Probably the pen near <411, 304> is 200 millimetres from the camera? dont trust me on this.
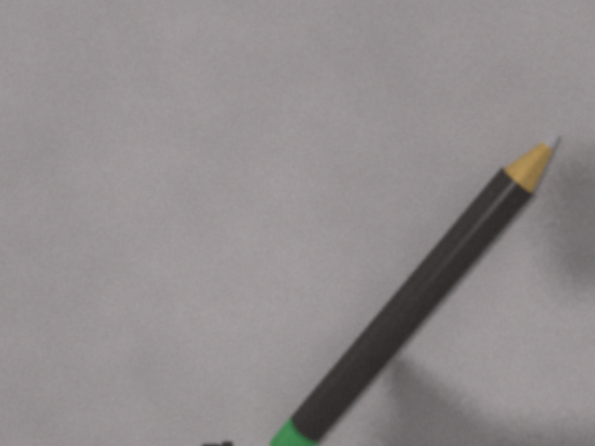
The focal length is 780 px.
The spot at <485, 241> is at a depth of 161 millimetres.
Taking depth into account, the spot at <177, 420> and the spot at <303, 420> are 33 millimetres apart.
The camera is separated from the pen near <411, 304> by 167 millimetres.
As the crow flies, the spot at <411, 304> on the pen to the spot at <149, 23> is 81 millimetres.
